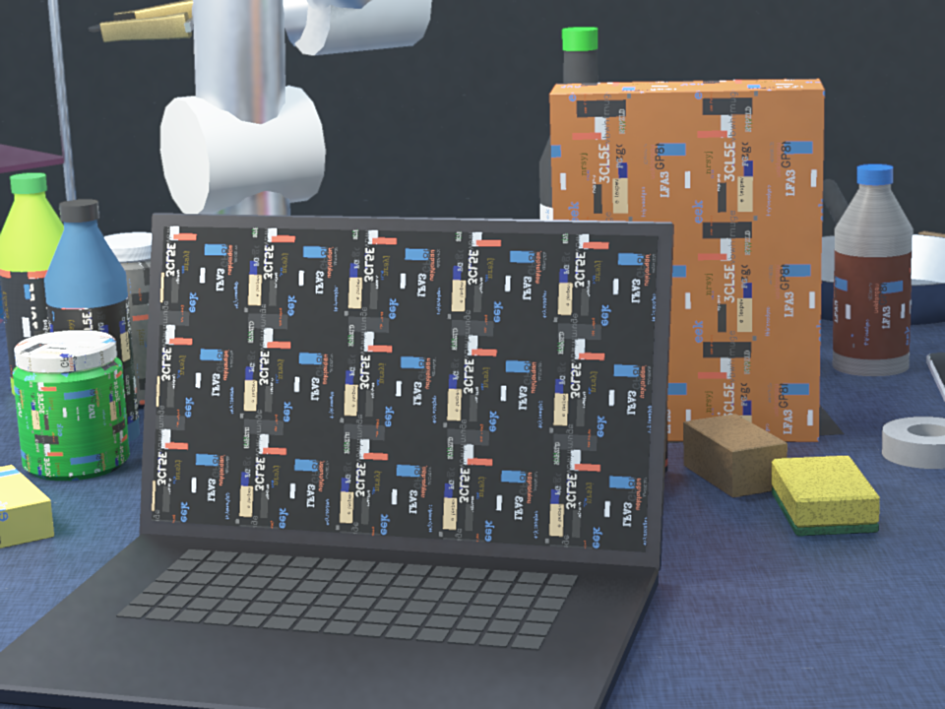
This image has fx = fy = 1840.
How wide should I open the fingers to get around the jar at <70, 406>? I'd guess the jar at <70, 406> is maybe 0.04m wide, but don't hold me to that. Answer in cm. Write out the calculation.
Depth ≈ 140.6 cm
Opposite edges: (16, 411), (124, 400)
Span in pixels = √((124 − 16)² + (411 − 400)²) = 109 px
Actual span = depth × span in pixels ÷ focal length = 140.6 × 109 ÷ 1840 = 8.3 cm
